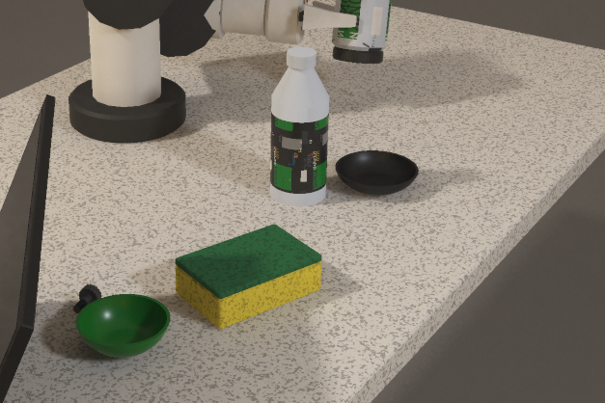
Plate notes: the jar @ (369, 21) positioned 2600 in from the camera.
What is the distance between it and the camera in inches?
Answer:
That 2600 in doesn't fit this picture. I'd estimate 55.3 in.
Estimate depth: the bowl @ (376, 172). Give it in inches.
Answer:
about 51.5 in
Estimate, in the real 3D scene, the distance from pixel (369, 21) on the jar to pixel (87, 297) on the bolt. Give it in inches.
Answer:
about 21.1 in
